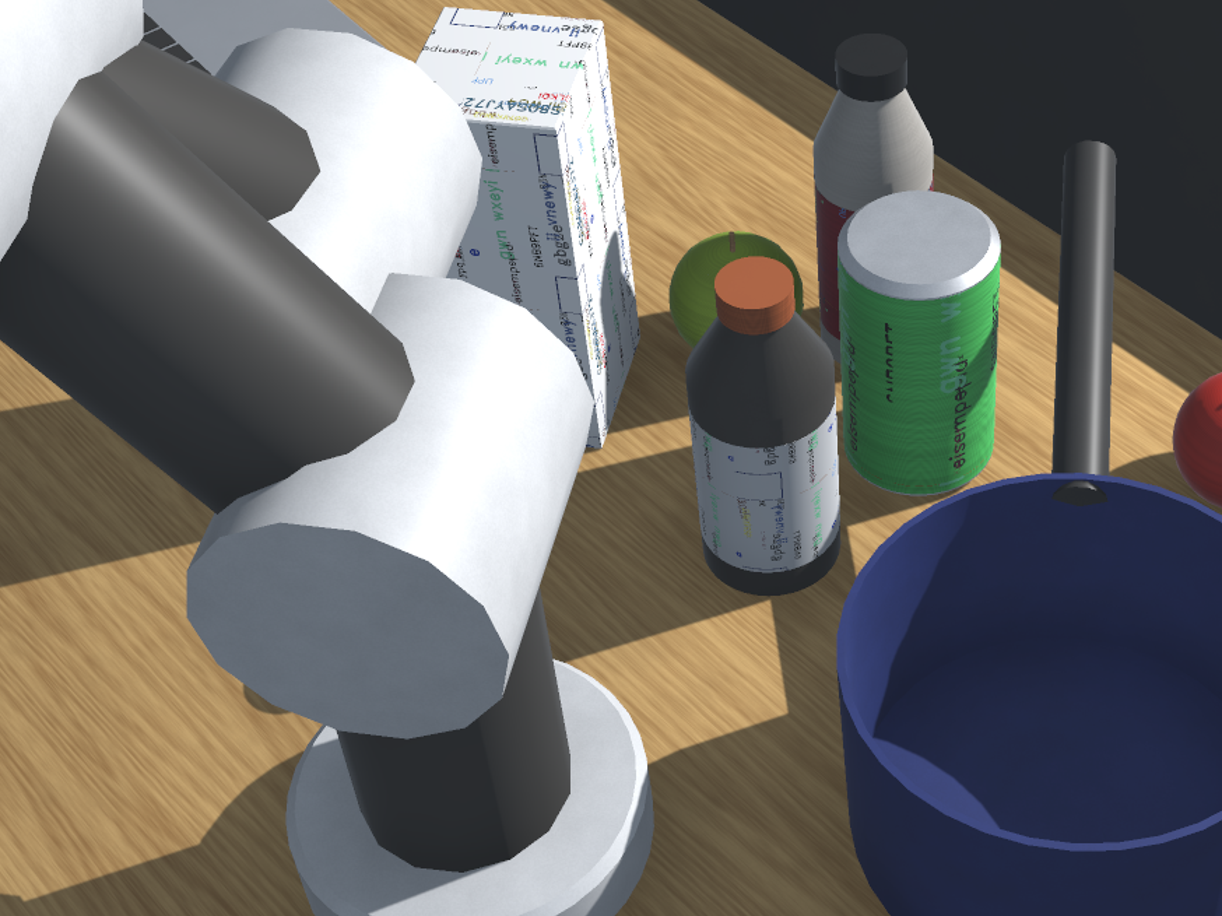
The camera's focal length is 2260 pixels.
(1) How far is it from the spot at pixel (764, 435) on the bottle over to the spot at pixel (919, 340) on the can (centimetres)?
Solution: About 8cm.
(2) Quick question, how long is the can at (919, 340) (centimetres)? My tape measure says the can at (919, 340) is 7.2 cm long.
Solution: 7.2cm.
